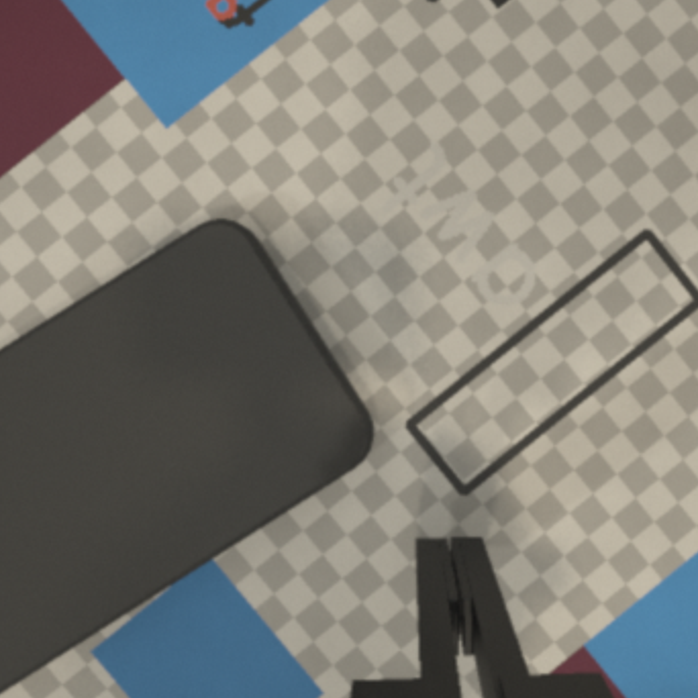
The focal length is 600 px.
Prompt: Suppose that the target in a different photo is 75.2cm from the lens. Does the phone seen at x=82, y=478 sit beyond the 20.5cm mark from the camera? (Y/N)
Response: N

